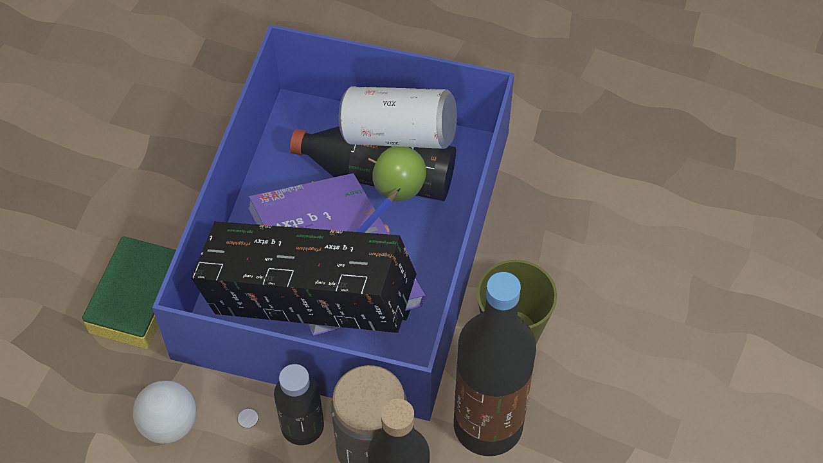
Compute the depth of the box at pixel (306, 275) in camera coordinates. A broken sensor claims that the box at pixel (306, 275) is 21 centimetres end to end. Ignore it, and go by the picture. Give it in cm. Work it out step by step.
Physical size ≈ 22.7 cm
Edge pixels: (197, 263), (412, 285)
Apparent size = sqrt((412 - 197)^2 + (285 - 263)^2) = 216 px
Focal length ≈ 1330 px
Distance from the camera = focal length * physical size / apparent size = 1330 * 22.7 / 216 = 139.8 cm
